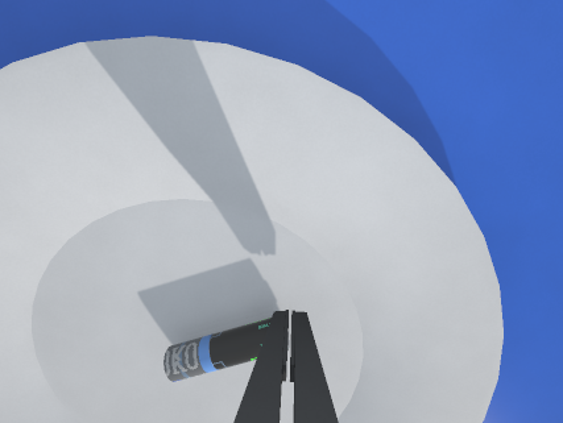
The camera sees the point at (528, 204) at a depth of 0.12 m.
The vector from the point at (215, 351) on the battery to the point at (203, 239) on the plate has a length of 0.04 m.
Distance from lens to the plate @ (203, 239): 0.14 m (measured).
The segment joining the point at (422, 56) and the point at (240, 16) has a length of 0.07 m.
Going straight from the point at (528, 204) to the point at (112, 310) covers 0.19 m.
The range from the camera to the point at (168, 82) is 0.11 m.
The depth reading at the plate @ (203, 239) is 0.14 m.
